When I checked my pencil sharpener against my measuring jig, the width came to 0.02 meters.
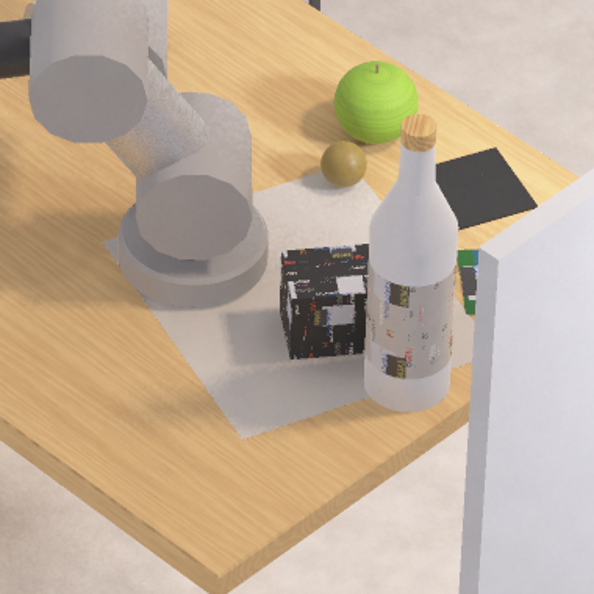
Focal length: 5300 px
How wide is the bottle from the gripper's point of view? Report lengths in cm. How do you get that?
Distance from the camera ~ 456.1 cm
Edge pixels: (370, 261), (456, 265)
Apparent span = sqrt((456 - 370)**2 + (265 - 261)**2) = 86 px
Actual span = distance from the camera * apparent span / focal length = 456.1 * 86 / 5300 = 7.4 cm
